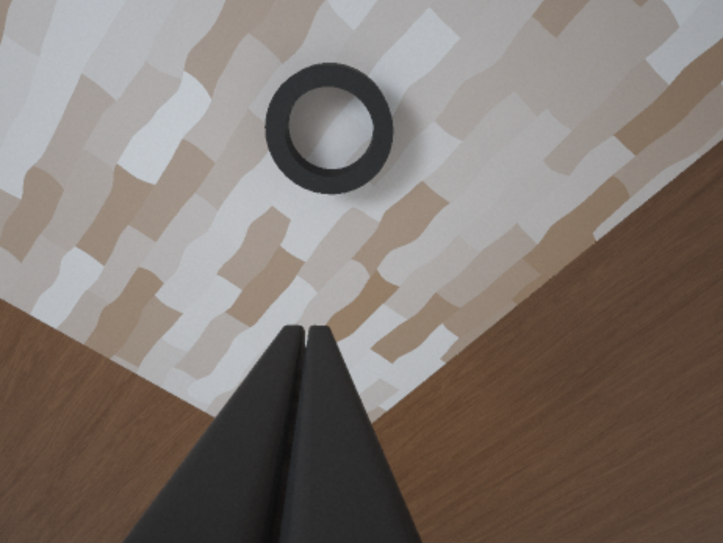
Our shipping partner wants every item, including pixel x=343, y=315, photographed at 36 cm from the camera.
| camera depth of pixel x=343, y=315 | 48.2 cm |
